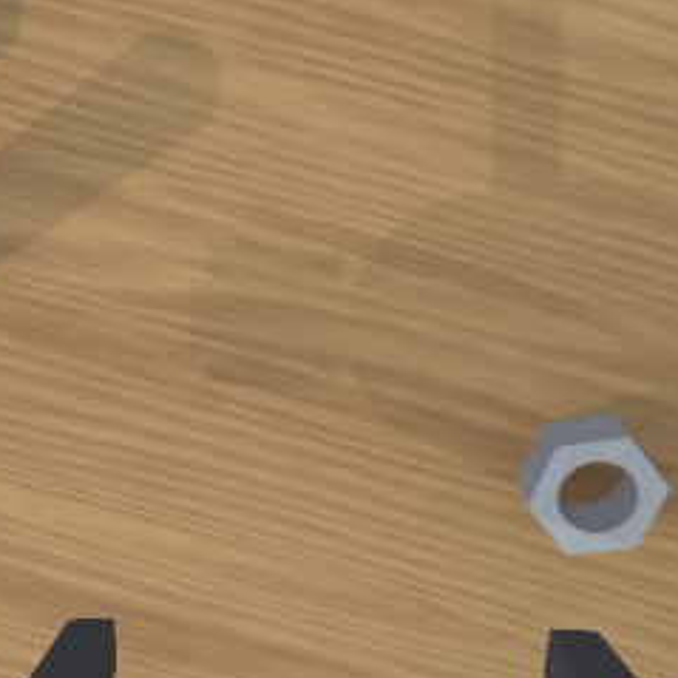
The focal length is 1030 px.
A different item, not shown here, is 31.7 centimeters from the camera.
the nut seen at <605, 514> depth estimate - 29 centimeters
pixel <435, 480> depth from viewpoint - 29.7 centimeters
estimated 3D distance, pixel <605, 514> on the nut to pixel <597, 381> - 3.7 centimeters
